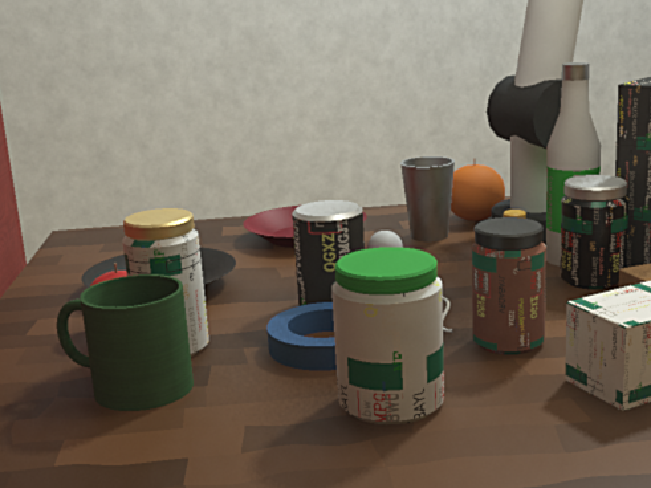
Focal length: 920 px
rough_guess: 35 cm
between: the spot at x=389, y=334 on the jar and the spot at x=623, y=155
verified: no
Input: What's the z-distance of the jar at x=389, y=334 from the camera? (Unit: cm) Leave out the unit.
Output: 70.3
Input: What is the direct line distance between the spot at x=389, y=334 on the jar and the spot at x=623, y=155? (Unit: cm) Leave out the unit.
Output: 44.4
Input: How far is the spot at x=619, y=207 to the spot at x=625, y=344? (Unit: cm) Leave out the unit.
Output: 29.4
